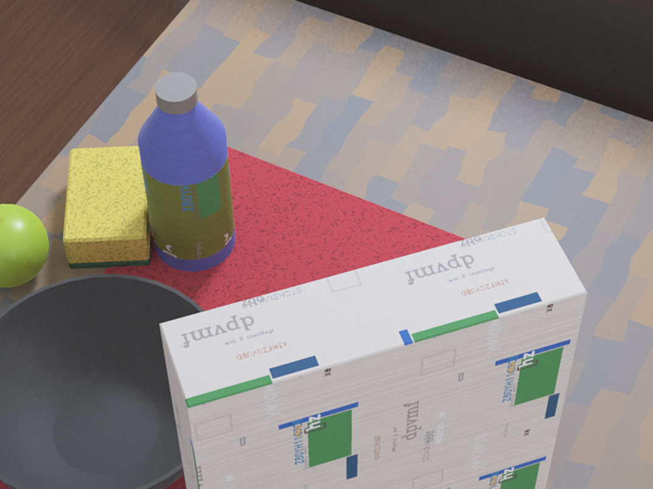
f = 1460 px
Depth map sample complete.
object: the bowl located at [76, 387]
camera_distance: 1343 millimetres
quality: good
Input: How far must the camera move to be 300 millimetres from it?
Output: 1043 millimetres
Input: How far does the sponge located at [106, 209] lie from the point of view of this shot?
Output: 1428 millimetres
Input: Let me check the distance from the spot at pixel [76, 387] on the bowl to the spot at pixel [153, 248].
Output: 179 millimetres
